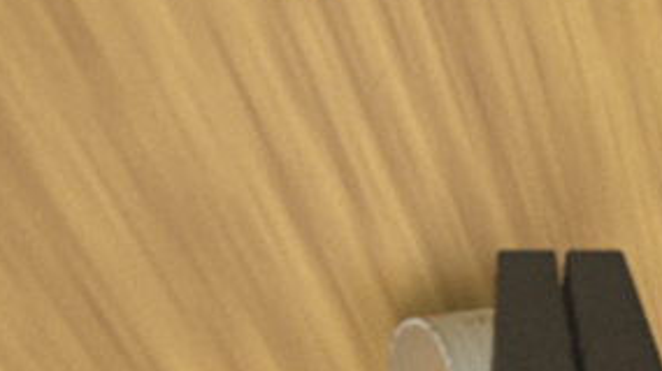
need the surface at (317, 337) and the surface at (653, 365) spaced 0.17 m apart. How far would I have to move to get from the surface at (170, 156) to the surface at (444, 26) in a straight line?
0.074 m
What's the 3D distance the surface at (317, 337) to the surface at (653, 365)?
0.187 m
